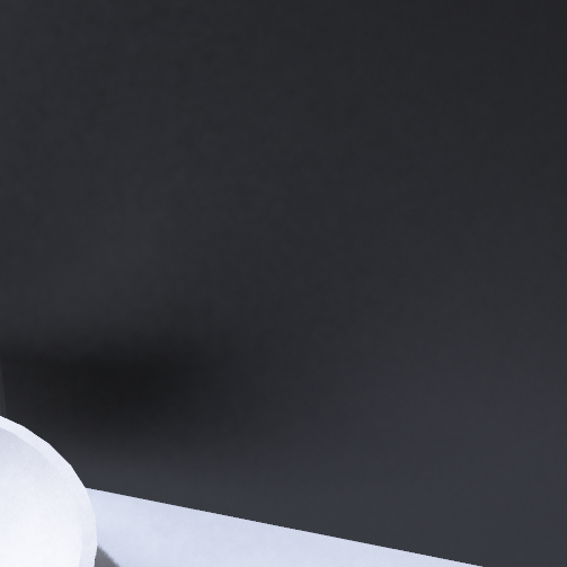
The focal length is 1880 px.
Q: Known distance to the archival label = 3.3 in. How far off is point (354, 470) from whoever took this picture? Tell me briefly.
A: Its depth is about 16.4 in.
